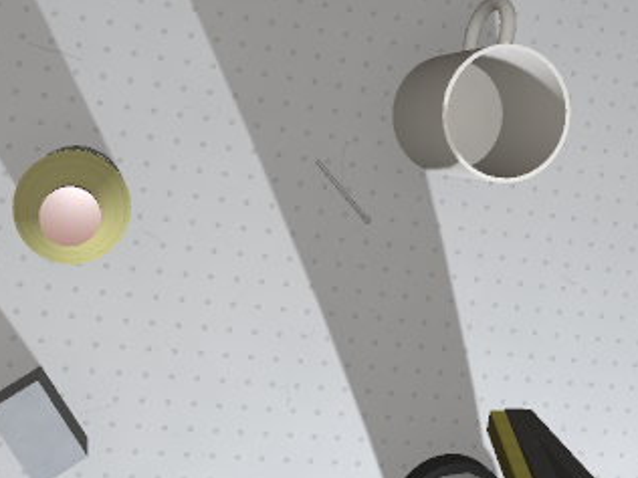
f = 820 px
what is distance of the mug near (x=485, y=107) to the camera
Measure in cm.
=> Approximately 60.5 centimeters.
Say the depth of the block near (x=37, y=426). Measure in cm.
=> The camera is 52.1 centimeters from the block near (x=37, y=426).
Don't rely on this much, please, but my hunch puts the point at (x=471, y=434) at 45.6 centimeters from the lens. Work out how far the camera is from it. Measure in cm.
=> The camera is 64.3 centimeters from the point at (x=471, y=434).
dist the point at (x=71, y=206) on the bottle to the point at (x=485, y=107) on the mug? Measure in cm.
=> Straight line: 33.1 centimeters.
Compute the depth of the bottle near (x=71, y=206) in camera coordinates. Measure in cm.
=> The depth is 39.9 centimeters.
